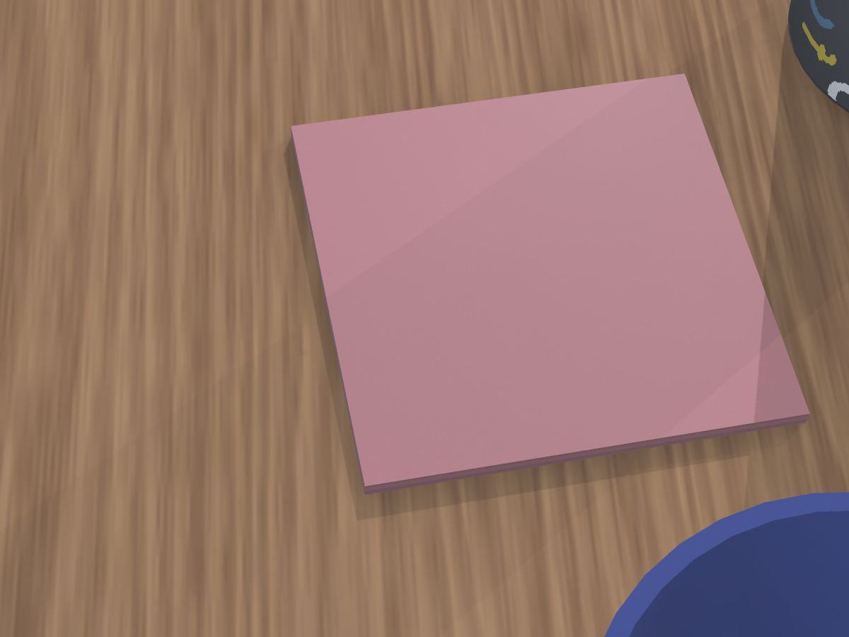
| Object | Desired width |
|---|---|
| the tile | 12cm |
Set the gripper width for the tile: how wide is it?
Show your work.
Depth: about 38.0 cm
Edge pixels: (327, 310), (746, 242)
Span in the image = sqrt((746 - 327)^2 + (310 - 242)^2) = 424 px
Focal length: about 1740 px
Actual span = depth * span in the image / focal length = 38.0 * 424 / 1740 = 9.3 cm
